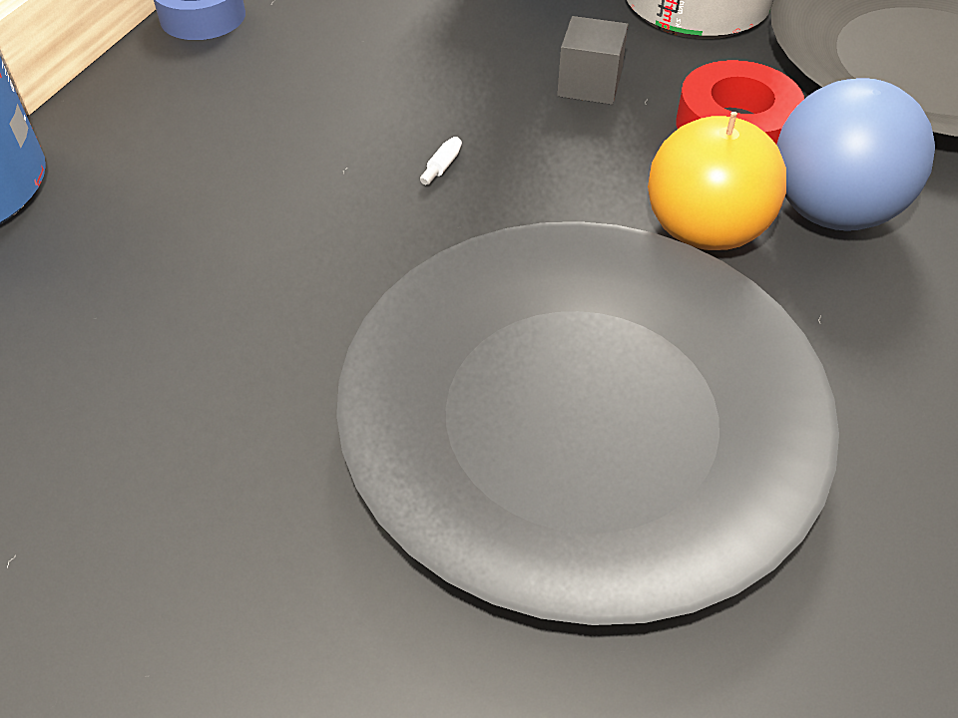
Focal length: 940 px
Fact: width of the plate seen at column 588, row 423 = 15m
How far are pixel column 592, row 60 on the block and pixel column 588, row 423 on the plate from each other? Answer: 0.216m
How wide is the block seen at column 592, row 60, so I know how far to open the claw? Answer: 0.032m
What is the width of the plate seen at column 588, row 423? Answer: Roughly 0.185m. The 15m figure must have the wrong number or unit.
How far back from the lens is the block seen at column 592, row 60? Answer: 0.486m
